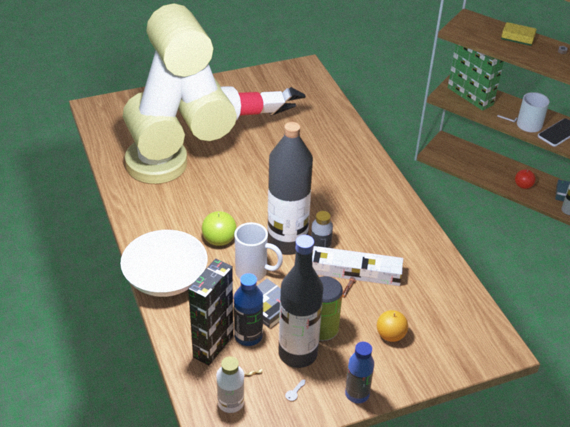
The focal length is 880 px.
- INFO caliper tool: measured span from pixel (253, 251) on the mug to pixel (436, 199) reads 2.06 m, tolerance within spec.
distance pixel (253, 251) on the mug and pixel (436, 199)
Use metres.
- 2.06 m
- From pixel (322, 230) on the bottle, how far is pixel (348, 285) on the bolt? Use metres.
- 0.18 m
